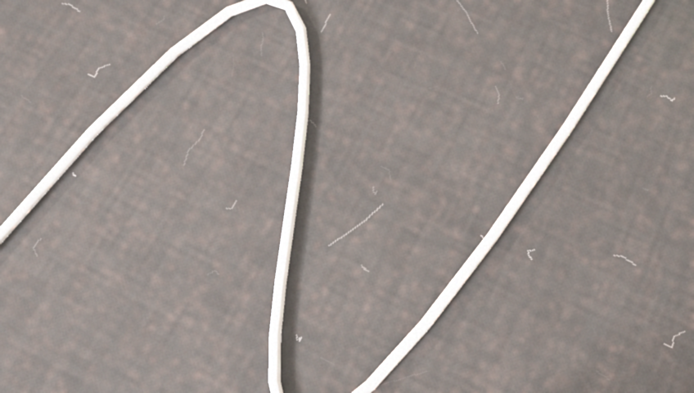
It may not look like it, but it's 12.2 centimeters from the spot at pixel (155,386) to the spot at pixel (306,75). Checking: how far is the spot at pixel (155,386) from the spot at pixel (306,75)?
12.2 centimeters
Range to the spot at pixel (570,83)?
30.8 centimeters
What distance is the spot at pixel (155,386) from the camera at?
26.7 centimeters
